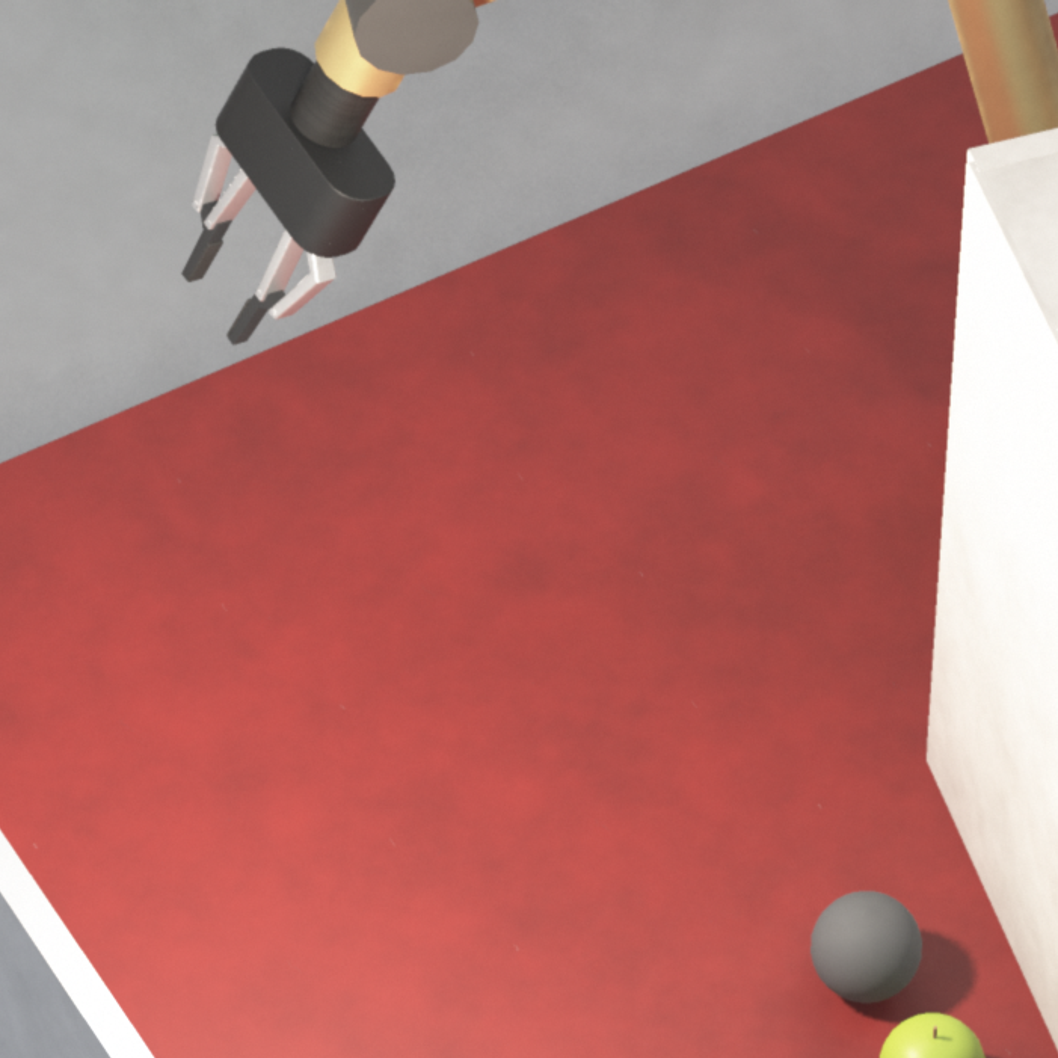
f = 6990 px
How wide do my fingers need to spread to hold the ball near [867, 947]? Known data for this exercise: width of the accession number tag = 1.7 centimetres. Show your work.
Distance ≈ 415.0 cm
Endpoints: (827, 908), (905, 986)
Size in the image = √((905 − 827)² + (986 − 908)²) = 110 px
Real size = distance × size in the image ÷ focal length = 415.0 × 110 ÷ 6990 = 6.5 cm
